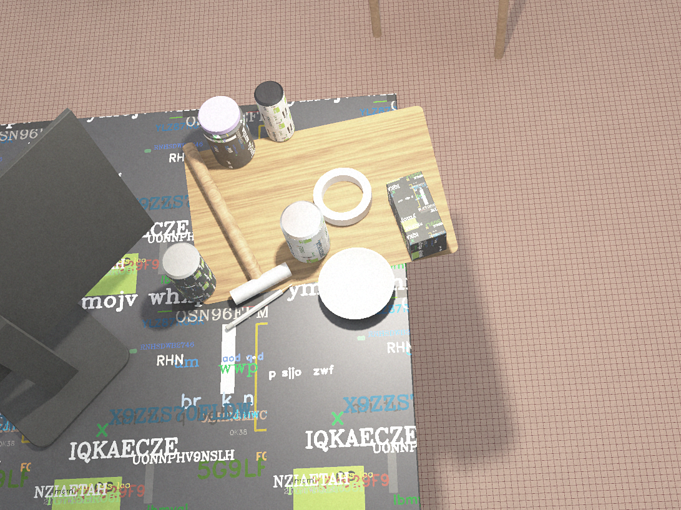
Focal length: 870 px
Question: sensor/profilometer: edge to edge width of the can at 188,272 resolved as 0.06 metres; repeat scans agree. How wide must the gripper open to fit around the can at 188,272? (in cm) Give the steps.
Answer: True span = 6.0 cm (as stated)
So the width is 6.0 cm.
